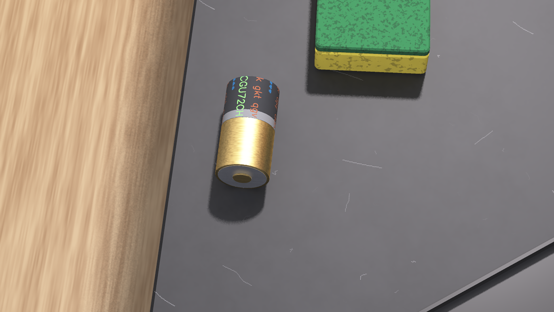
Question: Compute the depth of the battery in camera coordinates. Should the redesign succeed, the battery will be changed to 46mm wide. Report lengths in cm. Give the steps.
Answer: True size ≈ 3.2 cm
Edges: (221, 128), (274, 135)
Size in pixels = √((274 - 221)² + (135 - 128)²) = 53 px
Focal length ≈ 1440 px
Distance = focal length × true size / size in pixels = 1440 × 3.2 / 53 = 86.9 cm
